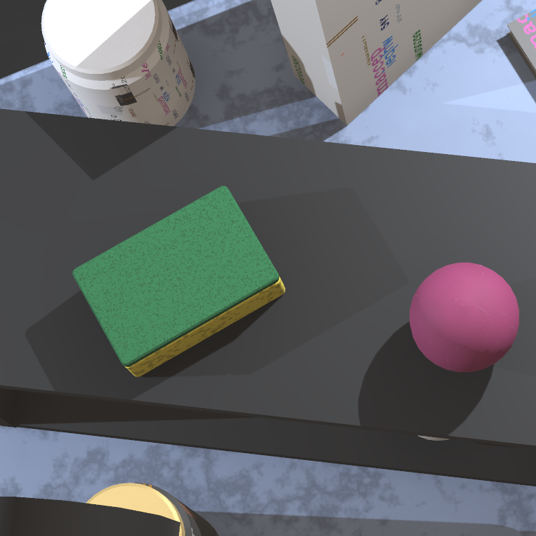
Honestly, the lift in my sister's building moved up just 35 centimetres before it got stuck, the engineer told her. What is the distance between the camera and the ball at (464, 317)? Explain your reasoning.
Actual span ≈ 6.0 cm
Edge pixels: (409, 317), (519, 317)
Span in the image = 519 - 409 = 110 px
Focal length ≈ 1650 px
Distance = focal length × actual span / span in the image = 1650 × 6.0 / 110 = 90.0 cm
